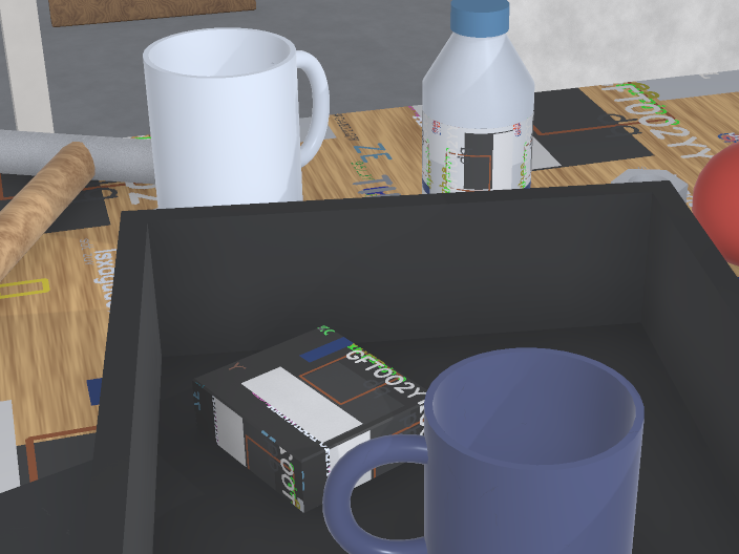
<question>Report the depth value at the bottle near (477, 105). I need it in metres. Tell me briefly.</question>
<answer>Depth: 0.706 m.</answer>
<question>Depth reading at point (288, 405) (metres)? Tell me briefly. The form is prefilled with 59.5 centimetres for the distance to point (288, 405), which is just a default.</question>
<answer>I'd estimate 0.589 m.</answer>
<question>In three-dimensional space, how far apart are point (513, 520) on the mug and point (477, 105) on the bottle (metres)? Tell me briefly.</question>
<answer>approx 0.293 m</answer>
